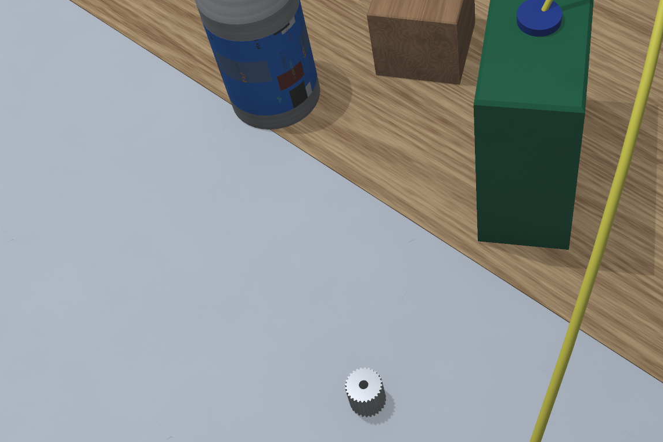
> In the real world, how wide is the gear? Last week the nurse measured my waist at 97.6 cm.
~2 cm
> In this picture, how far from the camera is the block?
~62.4 cm
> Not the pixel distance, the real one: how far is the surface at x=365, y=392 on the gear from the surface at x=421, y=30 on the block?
~24.2 cm
